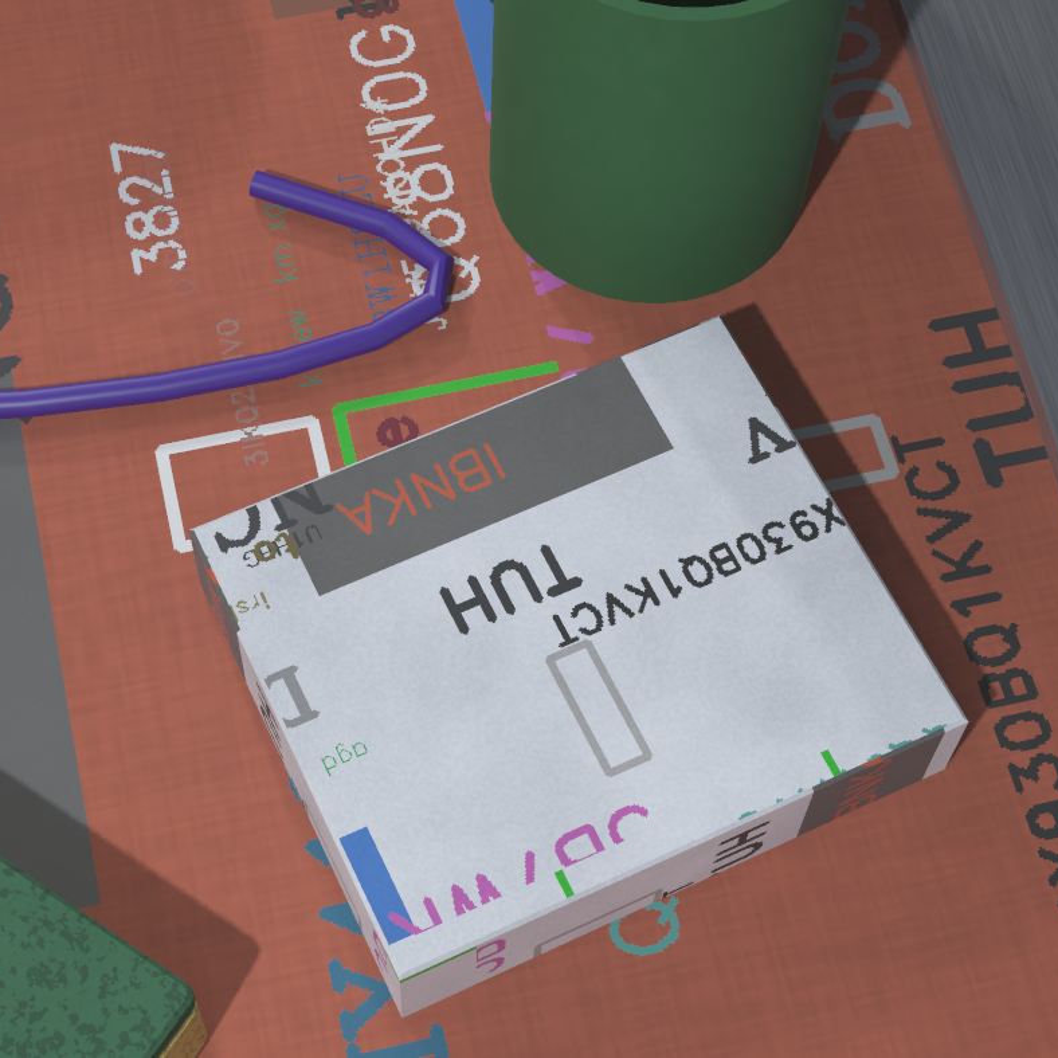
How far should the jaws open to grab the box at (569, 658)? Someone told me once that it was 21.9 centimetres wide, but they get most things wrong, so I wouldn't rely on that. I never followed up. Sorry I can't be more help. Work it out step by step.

Distance ≈ 44.2 cm
Endpoints: (290, 776), (846, 521)
Span in the image = sqrt((846 - 290)^2 + (776 - 521)^2) = 612 px
Focal length ≈ 2380 px
Physical span = distance * span in the image / focal length = 44.2 * 612 / 2380 = 11.4 cm
